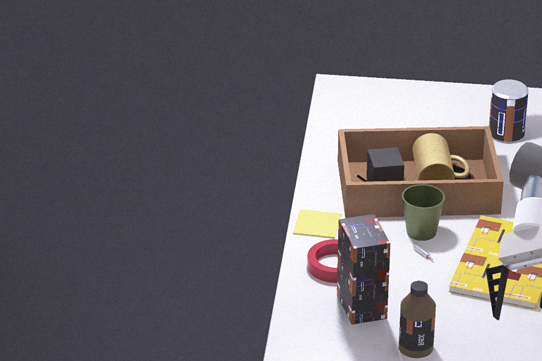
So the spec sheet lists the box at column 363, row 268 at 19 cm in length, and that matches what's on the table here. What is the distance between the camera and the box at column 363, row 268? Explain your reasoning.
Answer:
Actual size = 19.0 cm (your figure)
Edge pixels: (362, 322), (364, 215)
Size in pixels = sqrt((364 - 362)**2 + (322 - 215)**2) = 107 px
Focal length ~ 2050 px
Depth = focal length * actual size / size in pixels = 2050 * 19.0 / 107 = 364.0 cm
